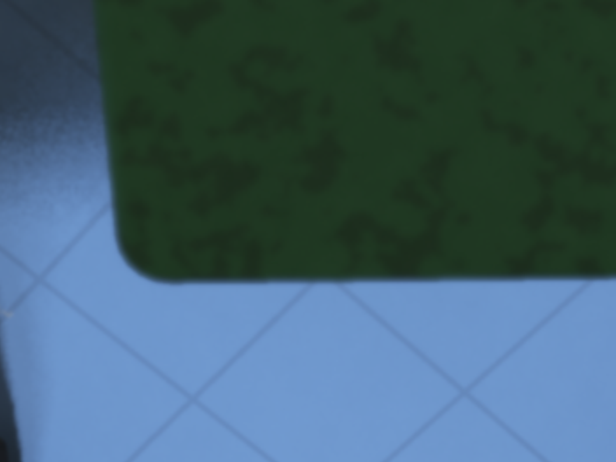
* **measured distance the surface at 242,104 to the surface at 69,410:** 5.7 cm.
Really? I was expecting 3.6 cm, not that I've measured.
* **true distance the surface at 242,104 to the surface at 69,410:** 5.7 cm.
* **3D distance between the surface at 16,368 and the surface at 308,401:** 3.1 cm.
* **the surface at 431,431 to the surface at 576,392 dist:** 1.6 cm.
